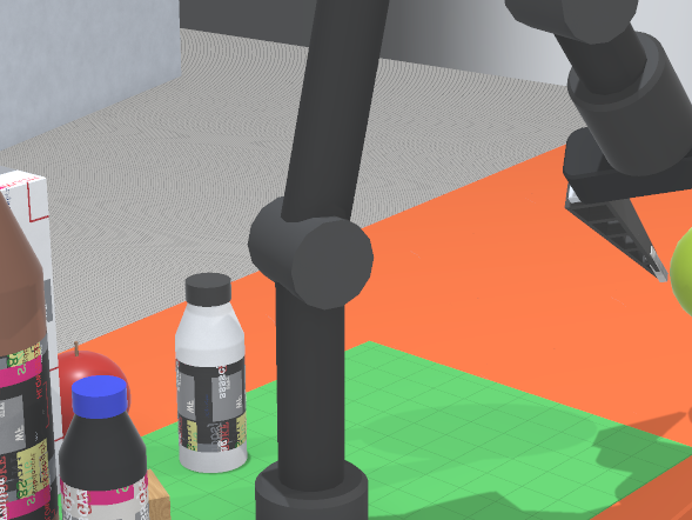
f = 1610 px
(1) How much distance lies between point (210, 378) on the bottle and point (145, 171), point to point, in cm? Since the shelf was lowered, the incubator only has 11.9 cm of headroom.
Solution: Around 383.3 cm, point to point.
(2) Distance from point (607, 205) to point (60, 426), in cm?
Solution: Straight line: 38 cm.
